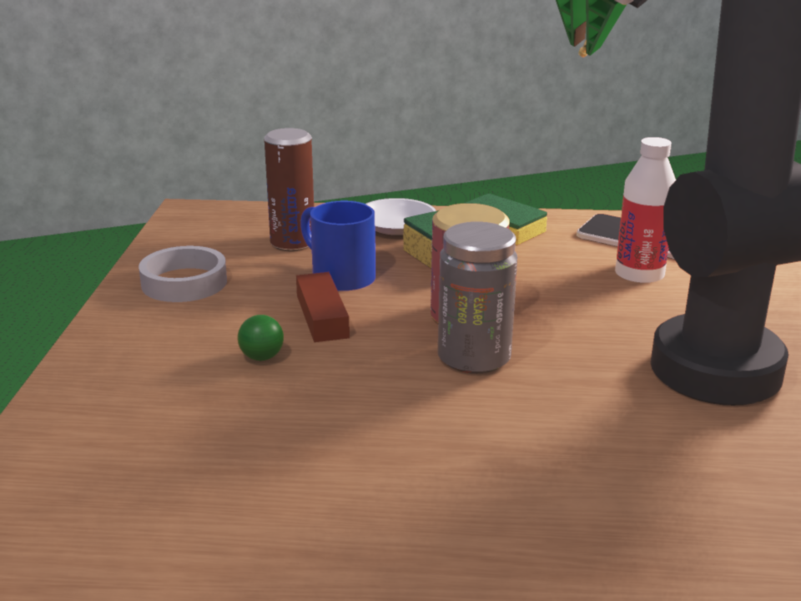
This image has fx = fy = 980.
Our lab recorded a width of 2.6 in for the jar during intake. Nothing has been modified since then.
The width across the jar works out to 2.6 in.
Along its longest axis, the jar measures 5.3 in.
